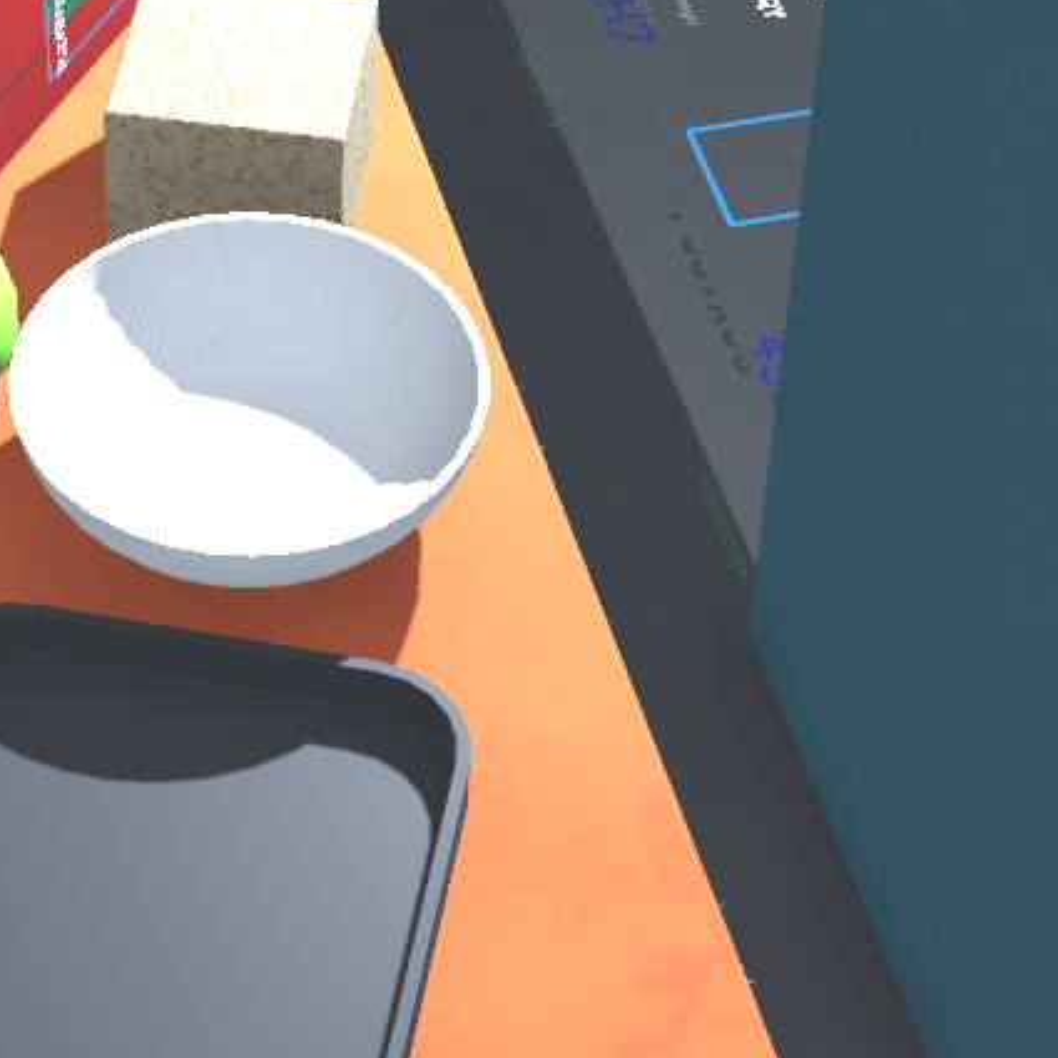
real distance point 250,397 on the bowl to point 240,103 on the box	9 cm
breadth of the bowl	14 cm
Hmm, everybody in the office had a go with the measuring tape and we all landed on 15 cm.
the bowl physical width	15 cm
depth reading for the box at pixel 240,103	138 cm
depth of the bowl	136 cm
